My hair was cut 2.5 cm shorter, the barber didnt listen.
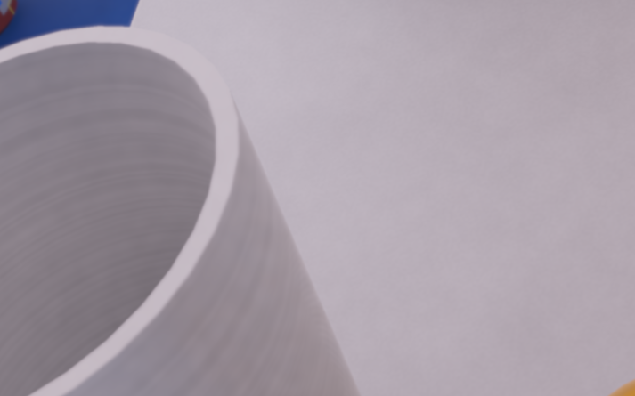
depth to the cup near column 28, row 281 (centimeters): 28.3
